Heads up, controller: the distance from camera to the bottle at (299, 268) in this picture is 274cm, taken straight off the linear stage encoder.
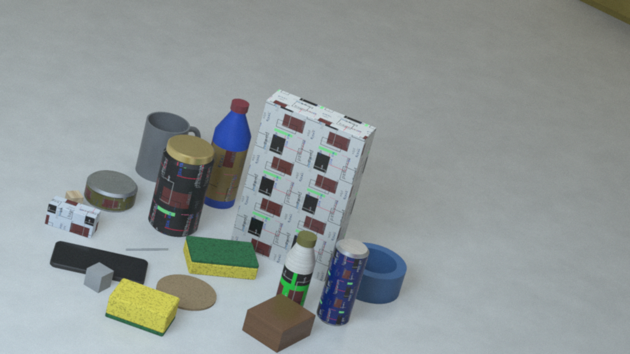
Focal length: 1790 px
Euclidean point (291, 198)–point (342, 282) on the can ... 19cm
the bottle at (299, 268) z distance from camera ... 274cm
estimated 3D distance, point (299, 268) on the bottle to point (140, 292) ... 25cm
